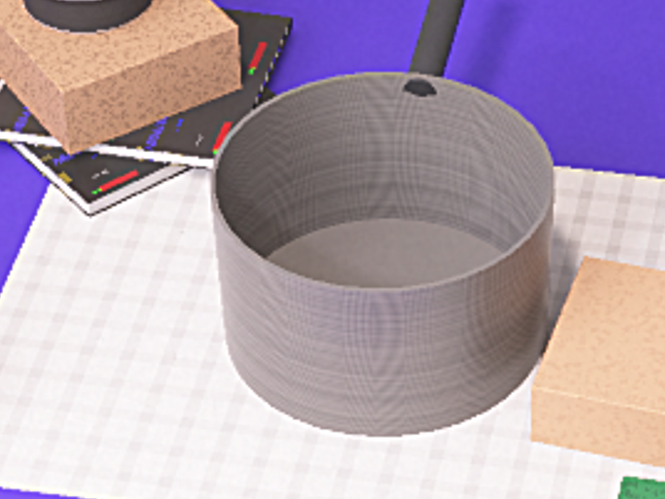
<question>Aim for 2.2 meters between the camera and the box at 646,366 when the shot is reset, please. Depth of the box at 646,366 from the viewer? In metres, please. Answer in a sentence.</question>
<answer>The camera is separated from the box at 646,366 by 1.76 meters.</answer>
